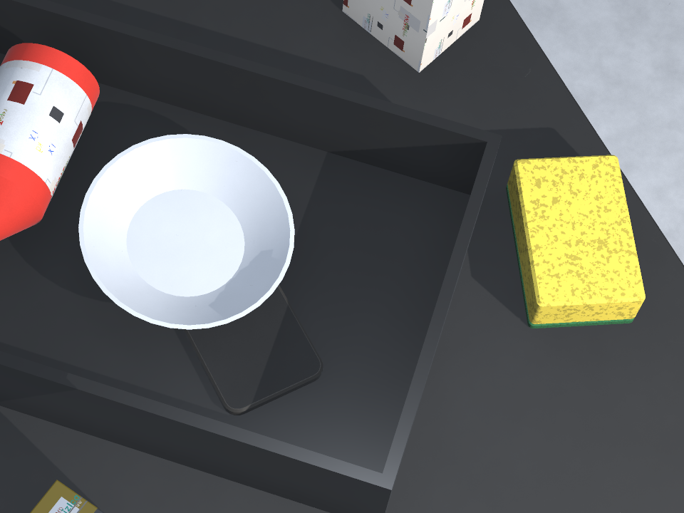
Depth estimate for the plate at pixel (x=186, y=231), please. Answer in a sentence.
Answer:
The camera is separated from the plate at pixel (x=186, y=231) by 105.8 cm.
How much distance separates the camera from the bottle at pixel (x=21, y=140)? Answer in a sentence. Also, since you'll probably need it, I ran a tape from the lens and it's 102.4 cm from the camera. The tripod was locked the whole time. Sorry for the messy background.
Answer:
The depth of the bottle at pixel (x=21, y=140) is 102.4 cm.
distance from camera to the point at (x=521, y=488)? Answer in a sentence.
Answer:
The z-distance from the camera to the point at (x=521, y=488) is 101.1 cm.
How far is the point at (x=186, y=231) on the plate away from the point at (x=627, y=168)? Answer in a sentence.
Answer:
Between the point at (x=186, y=231) on the plate and the point at (x=627, y=168), the distance is 114 cm.
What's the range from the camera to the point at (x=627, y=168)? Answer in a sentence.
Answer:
Seen from the camera, the point at (x=627, y=168) lies at a depth of 208.6 cm.
